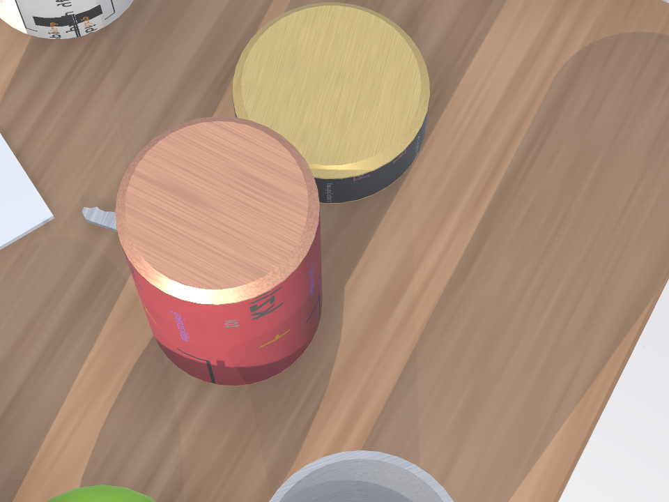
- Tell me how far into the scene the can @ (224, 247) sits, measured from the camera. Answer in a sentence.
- Its depth is about 533 millimetres.
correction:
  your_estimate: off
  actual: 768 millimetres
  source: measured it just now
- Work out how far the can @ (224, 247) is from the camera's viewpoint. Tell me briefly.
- 768 millimetres from the camera.
